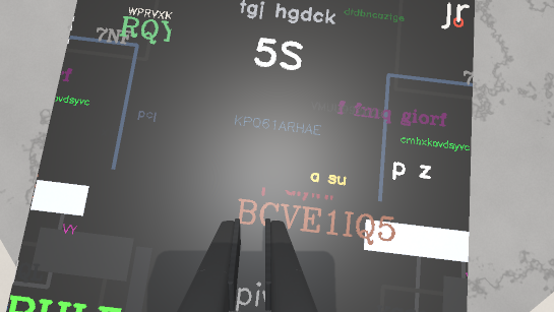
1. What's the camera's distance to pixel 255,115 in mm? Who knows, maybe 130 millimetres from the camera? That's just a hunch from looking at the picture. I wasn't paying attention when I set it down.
roughly 149 millimetres
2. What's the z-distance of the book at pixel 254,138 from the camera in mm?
roughly 148 millimetres
